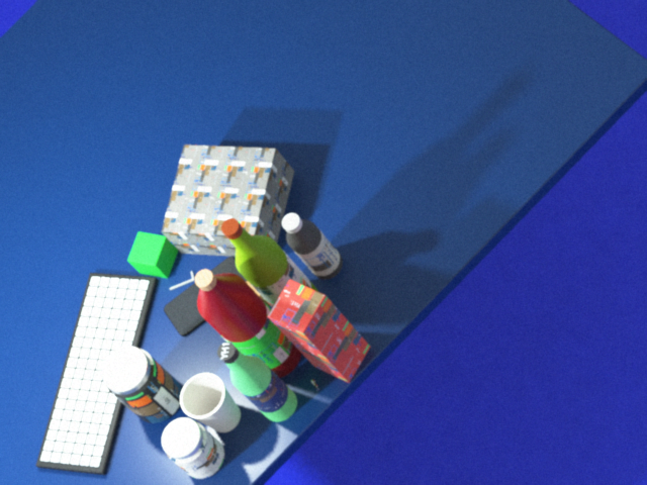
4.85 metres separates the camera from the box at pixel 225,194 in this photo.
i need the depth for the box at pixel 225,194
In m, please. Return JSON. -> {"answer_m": 4.85}
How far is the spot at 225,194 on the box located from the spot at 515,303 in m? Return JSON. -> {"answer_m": 1.08}
